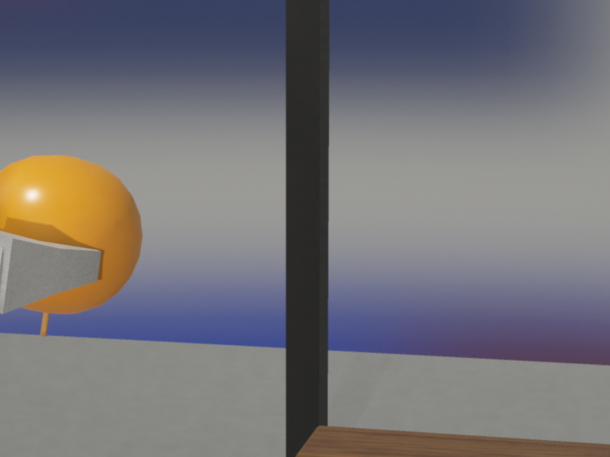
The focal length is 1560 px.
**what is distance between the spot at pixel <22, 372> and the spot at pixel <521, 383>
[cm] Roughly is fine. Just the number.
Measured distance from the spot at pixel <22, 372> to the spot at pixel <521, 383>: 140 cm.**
140

